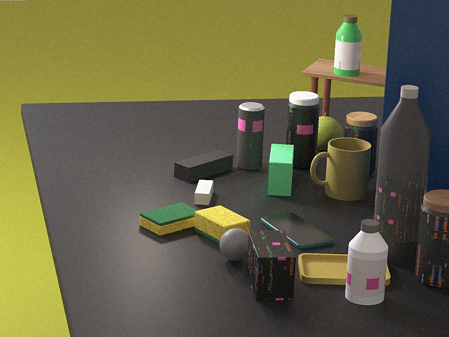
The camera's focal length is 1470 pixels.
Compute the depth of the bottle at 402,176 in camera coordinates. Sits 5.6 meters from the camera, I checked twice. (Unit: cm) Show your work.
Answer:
Depth ≈ 560.0 cm (given)
No estimate is needed, so the answer is 560.0 cm.
